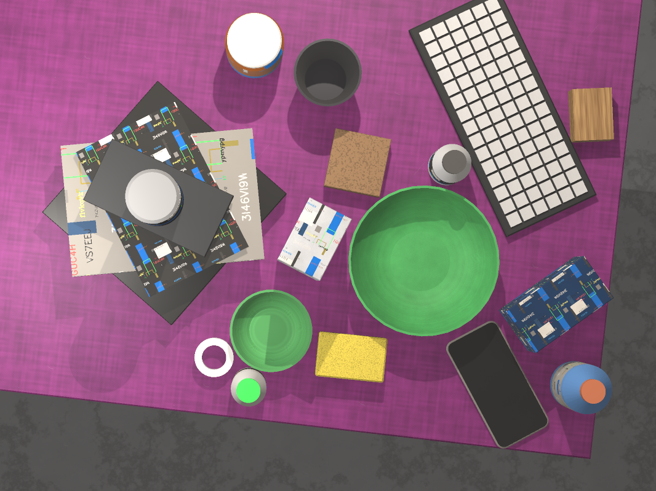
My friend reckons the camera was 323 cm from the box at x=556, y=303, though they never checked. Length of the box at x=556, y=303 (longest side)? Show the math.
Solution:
Distance from the camera ≈ 249.7 cm
Edges: (515, 333), (597, 274)
Apparent span = √((597 − 515)² + (333 − 274)²) = 101 px
Focal length ≈ 1960 px
Physical span = distance from the camera × apparent span / focal length = 249.7 × 101 / 1960 = 12.9 cm
